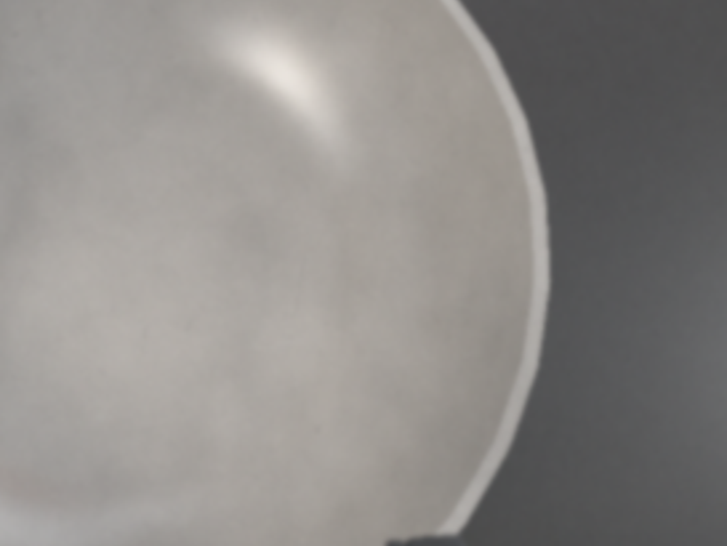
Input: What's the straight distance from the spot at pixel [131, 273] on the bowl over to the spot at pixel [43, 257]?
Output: approximately 0.024 m
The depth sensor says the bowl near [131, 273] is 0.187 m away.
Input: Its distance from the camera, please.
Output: 0.187 m
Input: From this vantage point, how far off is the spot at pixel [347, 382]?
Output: approximately 0.179 m
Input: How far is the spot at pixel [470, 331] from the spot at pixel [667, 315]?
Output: approximately 0.07 m
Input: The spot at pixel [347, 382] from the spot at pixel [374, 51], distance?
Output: approximately 0.077 m
